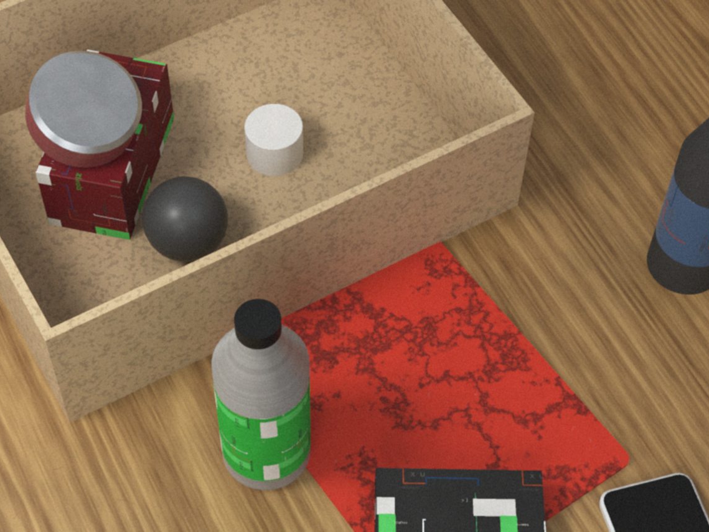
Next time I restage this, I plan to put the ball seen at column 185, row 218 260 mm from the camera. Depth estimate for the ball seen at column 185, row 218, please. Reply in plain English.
The camera is 1167 mm from the ball seen at column 185, row 218.
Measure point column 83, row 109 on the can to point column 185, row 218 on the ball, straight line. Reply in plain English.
Just about 112 mm.
